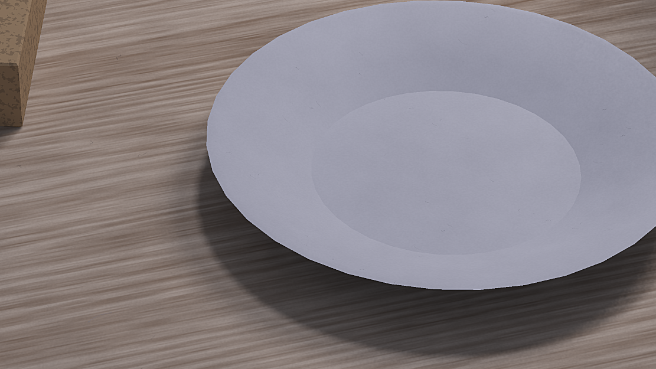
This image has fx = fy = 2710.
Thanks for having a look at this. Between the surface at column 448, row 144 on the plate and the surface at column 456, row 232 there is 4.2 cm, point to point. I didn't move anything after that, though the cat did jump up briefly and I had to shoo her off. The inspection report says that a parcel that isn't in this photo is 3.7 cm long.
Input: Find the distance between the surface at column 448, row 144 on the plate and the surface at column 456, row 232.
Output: 4.2 cm
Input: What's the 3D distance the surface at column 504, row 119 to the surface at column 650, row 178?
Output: 5.8 cm
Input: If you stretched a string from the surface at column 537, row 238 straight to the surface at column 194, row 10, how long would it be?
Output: 15.8 cm
